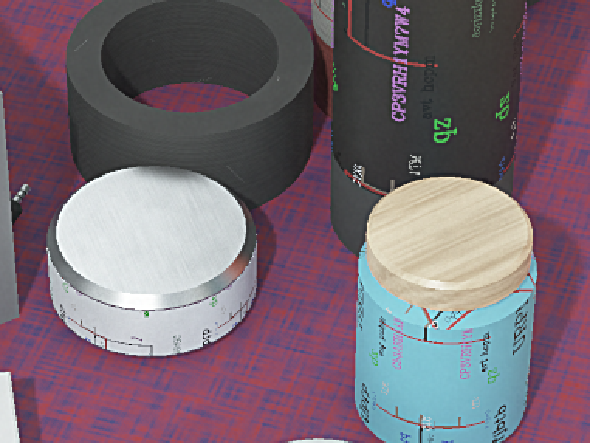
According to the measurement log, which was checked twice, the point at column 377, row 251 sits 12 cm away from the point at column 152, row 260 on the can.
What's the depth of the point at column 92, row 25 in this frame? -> 130 cm
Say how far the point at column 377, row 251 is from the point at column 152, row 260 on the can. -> 12 cm
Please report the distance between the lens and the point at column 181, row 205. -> 124 cm
